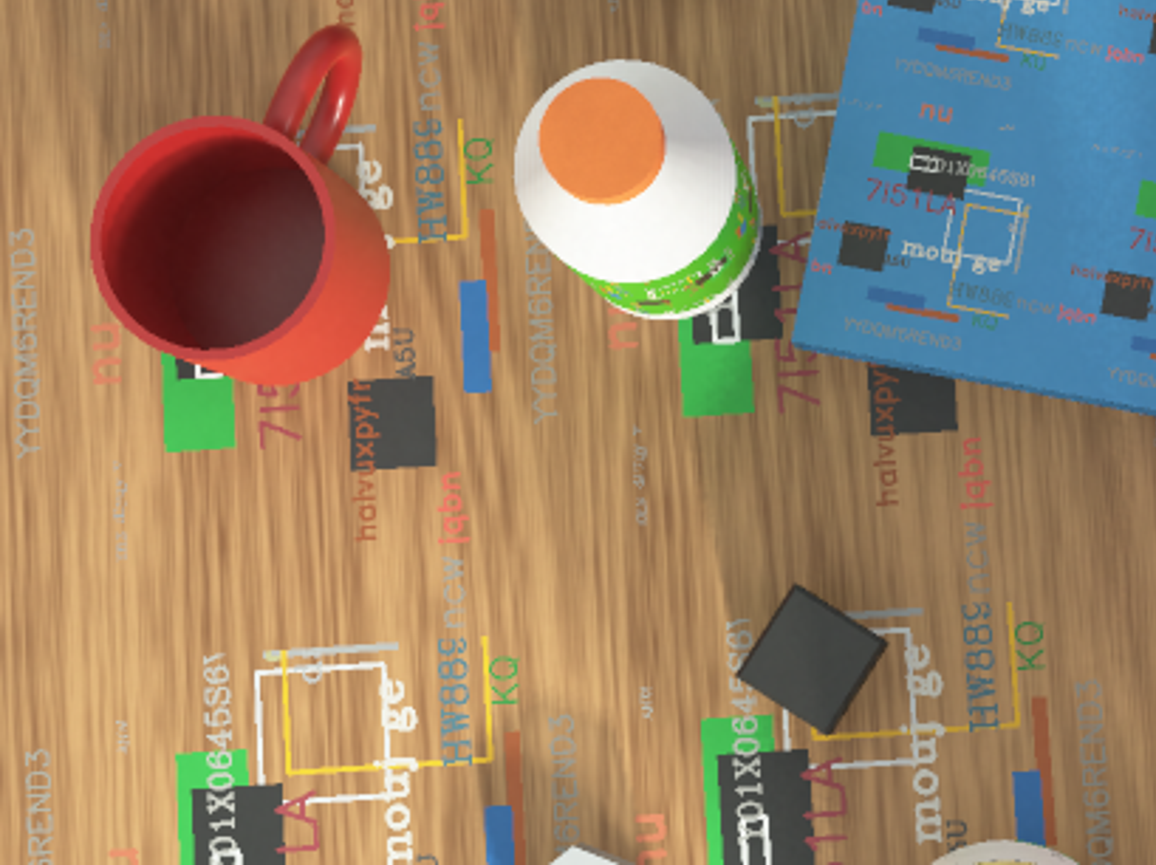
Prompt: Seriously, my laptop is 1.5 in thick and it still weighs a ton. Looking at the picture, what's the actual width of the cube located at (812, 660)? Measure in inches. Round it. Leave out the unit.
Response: 1

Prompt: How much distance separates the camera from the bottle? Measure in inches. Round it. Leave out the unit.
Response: 33

